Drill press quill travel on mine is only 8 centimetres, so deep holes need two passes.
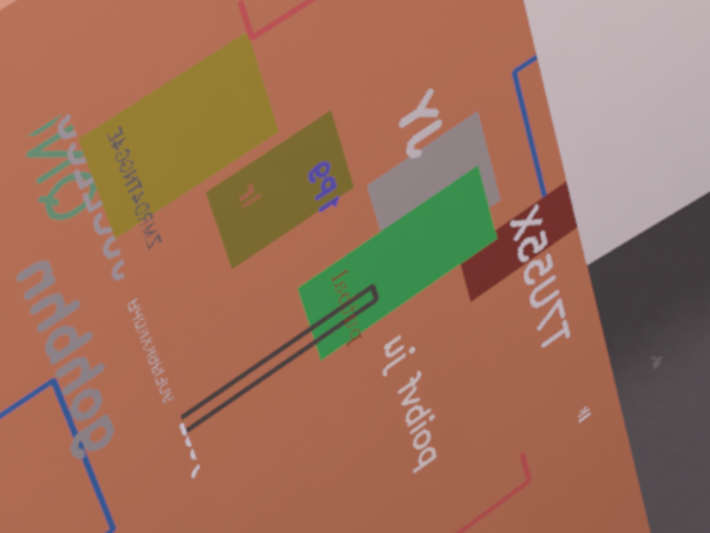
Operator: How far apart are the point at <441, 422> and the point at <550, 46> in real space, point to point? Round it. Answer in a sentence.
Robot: The direct distance between the point at <441, 422> and the point at <550, 46> works out to 13 centimetres.
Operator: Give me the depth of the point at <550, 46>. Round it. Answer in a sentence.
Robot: The distance from the camera to the point at <550, 46> is 48 centimetres.
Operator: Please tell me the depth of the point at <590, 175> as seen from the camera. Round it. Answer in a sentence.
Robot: The camera sees the point at <590, 175> at a depth of 50 centimetres.
